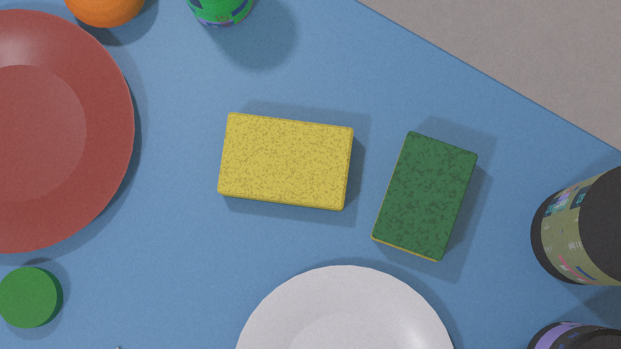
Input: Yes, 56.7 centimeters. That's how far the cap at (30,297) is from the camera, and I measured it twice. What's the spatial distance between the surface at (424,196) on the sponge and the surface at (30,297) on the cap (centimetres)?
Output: 24 cm
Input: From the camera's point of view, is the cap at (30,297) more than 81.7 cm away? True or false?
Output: false
